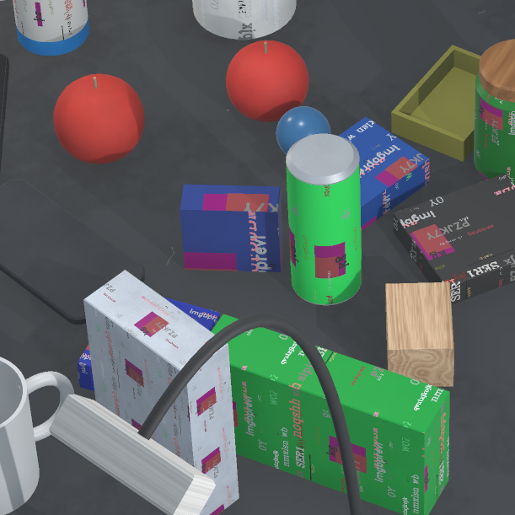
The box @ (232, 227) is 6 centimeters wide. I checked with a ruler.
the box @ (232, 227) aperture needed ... 6 centimeters
